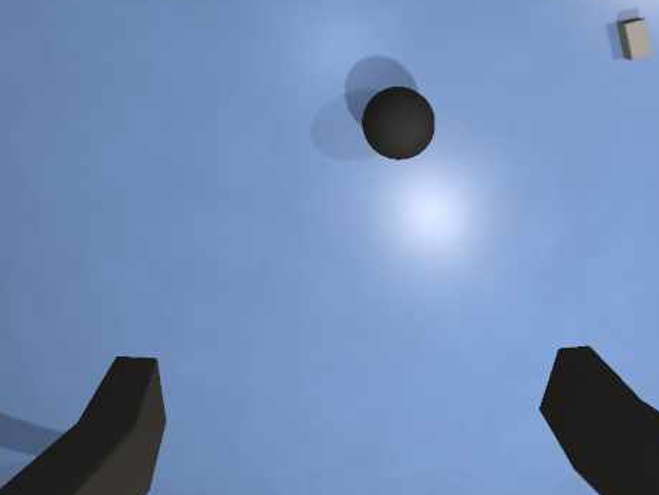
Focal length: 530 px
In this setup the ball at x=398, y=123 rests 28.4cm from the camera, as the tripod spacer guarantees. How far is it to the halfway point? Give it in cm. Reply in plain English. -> It works out to 14.2cm.
